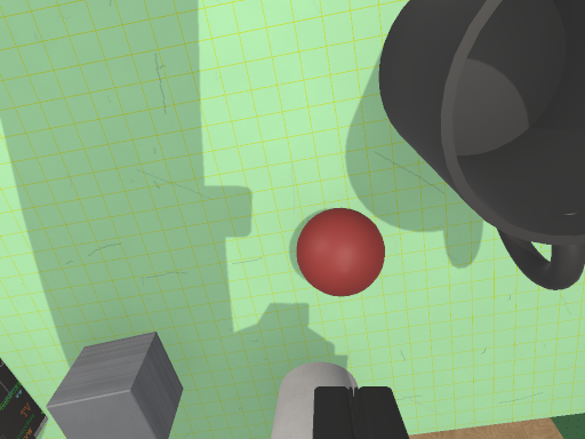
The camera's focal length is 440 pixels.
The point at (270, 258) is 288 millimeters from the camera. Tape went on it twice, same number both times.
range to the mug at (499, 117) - 245 millimeters
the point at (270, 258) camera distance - 288 millimeters
